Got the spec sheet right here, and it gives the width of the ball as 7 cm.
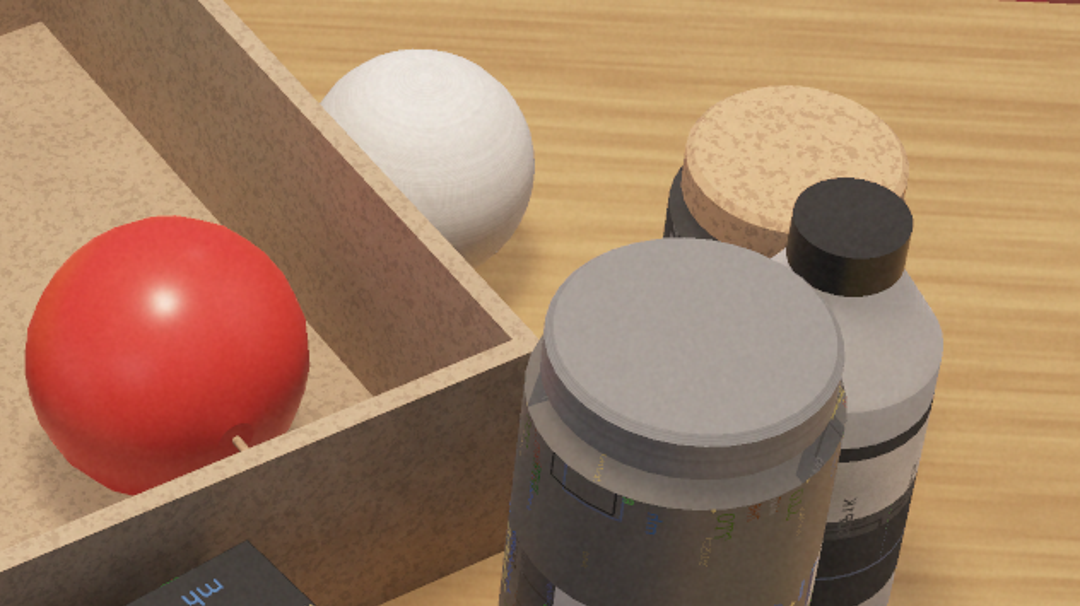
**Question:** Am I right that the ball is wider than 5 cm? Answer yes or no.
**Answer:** yes

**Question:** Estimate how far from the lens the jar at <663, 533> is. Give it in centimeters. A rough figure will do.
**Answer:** 115

